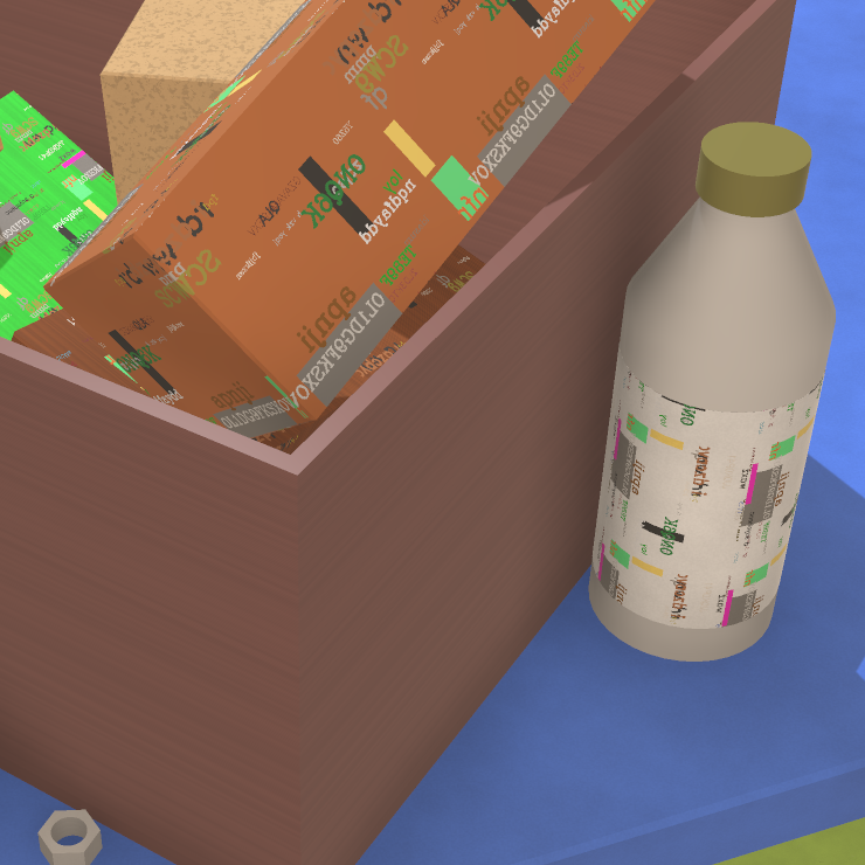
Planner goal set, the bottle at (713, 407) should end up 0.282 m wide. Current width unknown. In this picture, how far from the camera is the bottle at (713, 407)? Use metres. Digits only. 0.544
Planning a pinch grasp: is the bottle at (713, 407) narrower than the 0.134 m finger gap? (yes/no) Yes.
